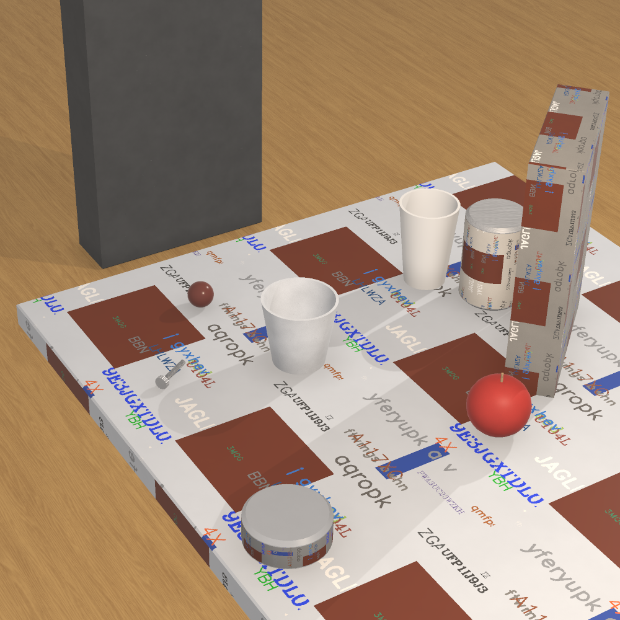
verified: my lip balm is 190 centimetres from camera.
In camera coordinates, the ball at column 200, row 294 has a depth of 168 centimetres.
